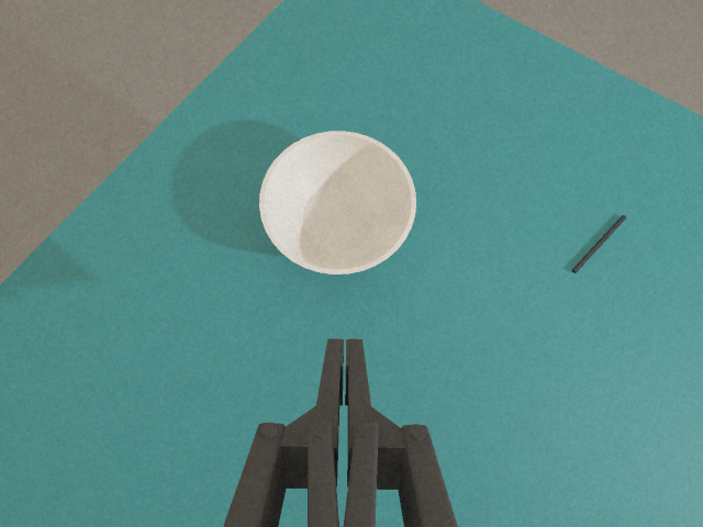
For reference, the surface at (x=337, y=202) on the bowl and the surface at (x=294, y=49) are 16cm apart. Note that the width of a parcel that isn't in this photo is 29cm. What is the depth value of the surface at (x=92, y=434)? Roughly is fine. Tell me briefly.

23cm.

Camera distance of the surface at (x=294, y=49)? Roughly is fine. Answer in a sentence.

It's 32cm away.

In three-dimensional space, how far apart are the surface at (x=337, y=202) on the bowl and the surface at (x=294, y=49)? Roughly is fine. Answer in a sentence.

It comes to 16cm.

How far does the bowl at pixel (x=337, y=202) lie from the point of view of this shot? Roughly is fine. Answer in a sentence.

The camera is 27cm from the bowl at pixel (x=337, y=202).

